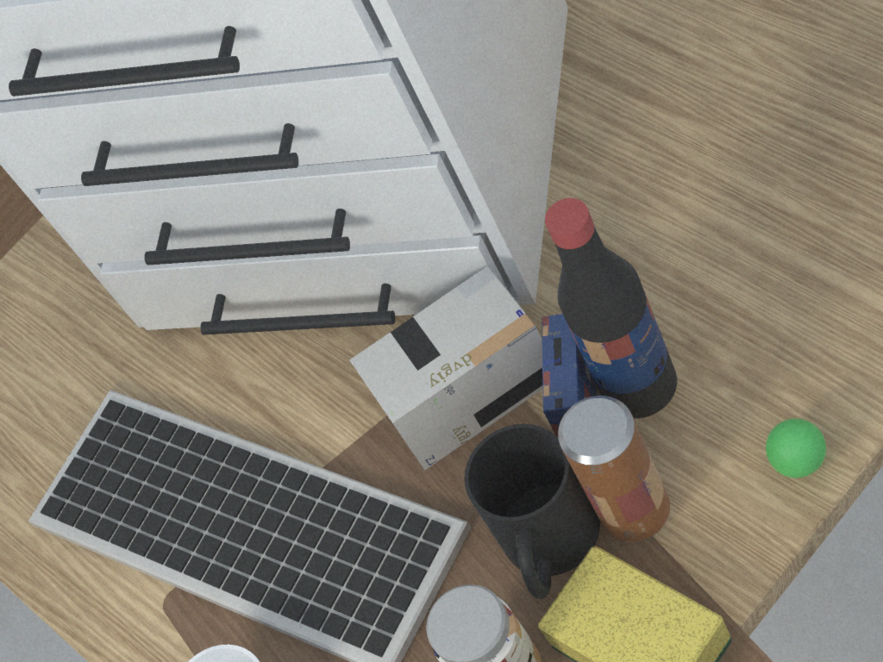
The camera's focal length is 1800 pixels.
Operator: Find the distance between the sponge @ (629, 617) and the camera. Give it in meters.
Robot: 1.24 meters.
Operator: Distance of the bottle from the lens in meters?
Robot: I'd estimate 1.25 meters.
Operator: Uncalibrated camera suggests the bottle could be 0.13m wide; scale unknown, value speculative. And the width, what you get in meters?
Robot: I'd say 0.06 meters.
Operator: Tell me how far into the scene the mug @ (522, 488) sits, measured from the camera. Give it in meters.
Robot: Estimated at 1.35 meters.
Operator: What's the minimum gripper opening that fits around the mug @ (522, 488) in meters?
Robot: The mug @ (522, 488): about 0.07 meters.
